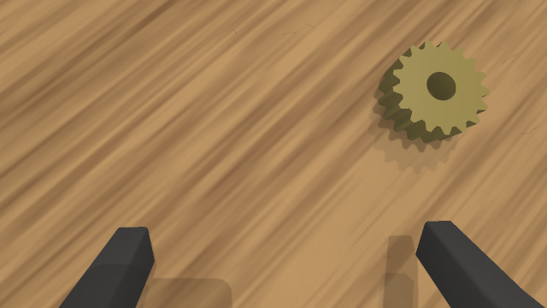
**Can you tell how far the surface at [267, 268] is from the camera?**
10.5 cm

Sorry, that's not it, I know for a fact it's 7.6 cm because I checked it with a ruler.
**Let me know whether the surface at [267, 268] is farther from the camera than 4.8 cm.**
yes

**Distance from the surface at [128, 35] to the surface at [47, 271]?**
6.6 cm

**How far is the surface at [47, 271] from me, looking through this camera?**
7.2 cm

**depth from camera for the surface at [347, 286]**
7.6 cm

